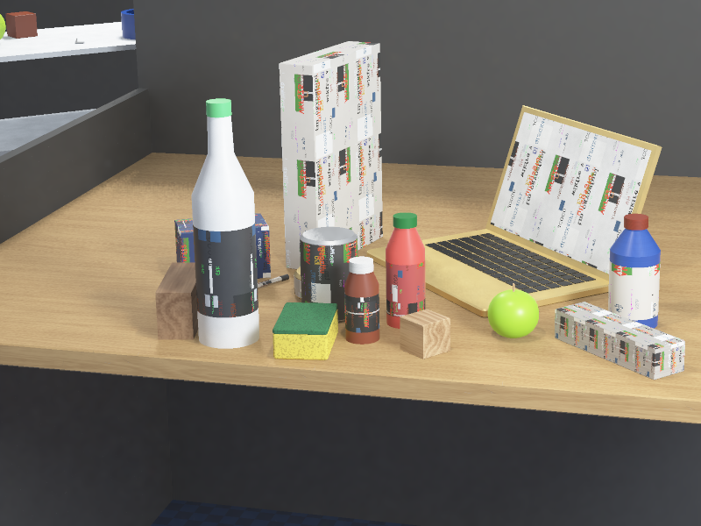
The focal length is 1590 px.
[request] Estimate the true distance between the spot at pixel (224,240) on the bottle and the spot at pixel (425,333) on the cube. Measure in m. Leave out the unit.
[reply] 0.27
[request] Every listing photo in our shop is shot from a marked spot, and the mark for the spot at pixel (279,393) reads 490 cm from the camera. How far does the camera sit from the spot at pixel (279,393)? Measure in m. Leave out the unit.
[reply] 4.9
